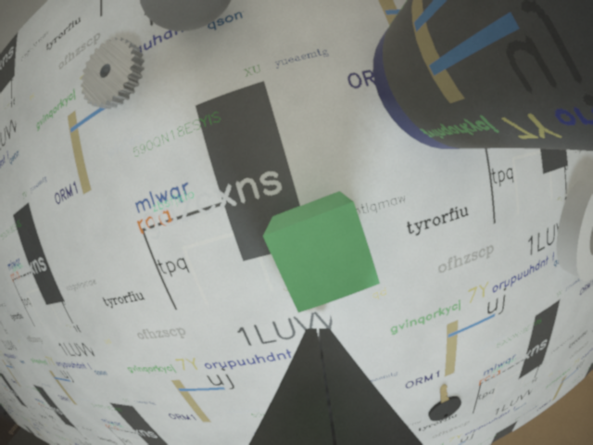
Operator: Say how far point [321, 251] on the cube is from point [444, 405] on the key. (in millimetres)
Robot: about 166 millimeters
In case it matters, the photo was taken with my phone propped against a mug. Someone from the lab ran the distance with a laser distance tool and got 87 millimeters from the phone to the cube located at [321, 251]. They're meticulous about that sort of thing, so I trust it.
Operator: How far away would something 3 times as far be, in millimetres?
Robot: 261 millimeters
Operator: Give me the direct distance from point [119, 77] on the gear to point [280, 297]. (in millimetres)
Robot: about 134 millimeters
